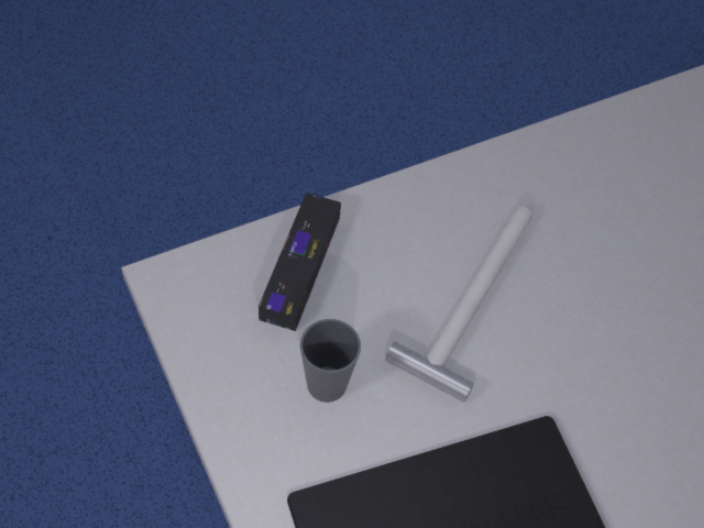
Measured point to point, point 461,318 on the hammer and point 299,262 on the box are 21.6 centimeters apart.
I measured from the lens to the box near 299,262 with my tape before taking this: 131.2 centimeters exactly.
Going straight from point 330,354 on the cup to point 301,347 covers 8.2 centimeters.
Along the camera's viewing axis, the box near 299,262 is 131.2 centimeters out.
